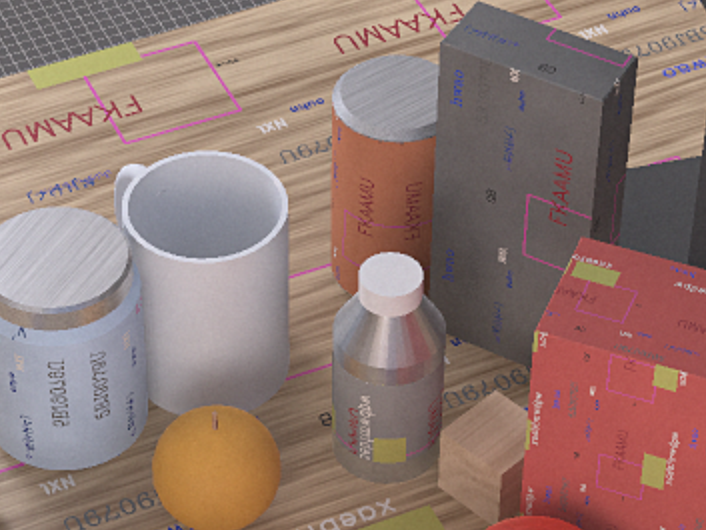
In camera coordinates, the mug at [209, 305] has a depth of 4.3 feet.
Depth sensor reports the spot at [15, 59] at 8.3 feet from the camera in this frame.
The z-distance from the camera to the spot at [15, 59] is 8.3 feet.
